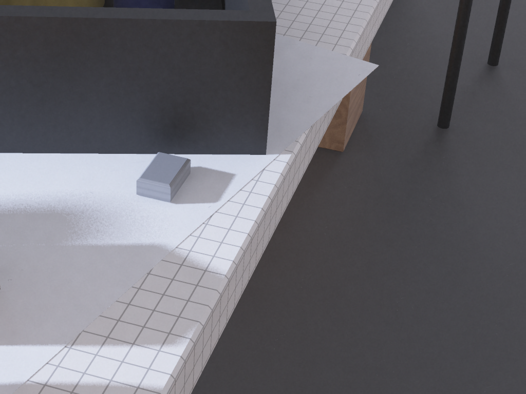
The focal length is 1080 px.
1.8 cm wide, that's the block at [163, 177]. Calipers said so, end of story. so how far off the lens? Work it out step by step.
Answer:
Real size = 1.8 cm (given)
Opposite edges: (147, 166), (180, 188)
Size in the image = √((180 - 147)² + (188 - 166)²) = 40 px
Depth = focal length · real size / size in the image = 1080 · 1.8 / 40 = 48.6 cm
